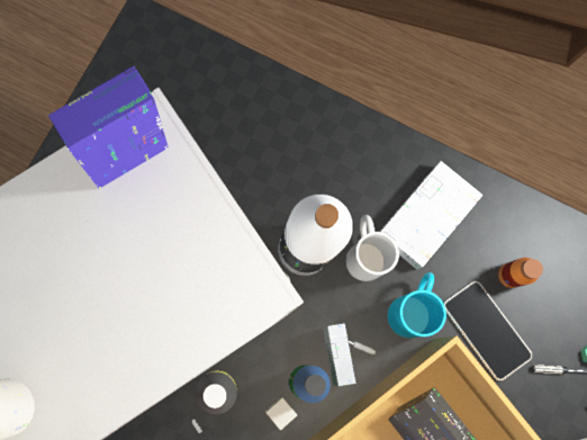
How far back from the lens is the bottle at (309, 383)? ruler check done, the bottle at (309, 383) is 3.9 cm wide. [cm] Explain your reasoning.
True size ≈ 3.9 cm (your figure)
Opposite edges: (301, 399), (317, 367)
Size in the image = √((317 − 301)² + (399 − 367)²) = 36 px
Focal length ≈ 760 px
Depth = focal length × true size ÷ size in the image = 760 × 3.9 ÷ 36 = 82.3 cm
